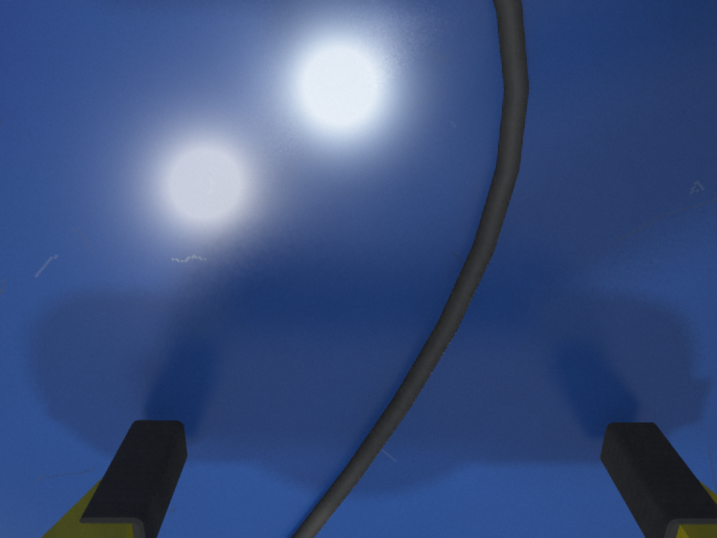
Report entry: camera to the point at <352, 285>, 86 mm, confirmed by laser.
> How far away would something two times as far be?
172 mm
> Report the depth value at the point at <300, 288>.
about 86 mm
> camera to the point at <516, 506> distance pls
about 102 mm
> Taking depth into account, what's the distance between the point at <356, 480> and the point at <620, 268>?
about 52 mm
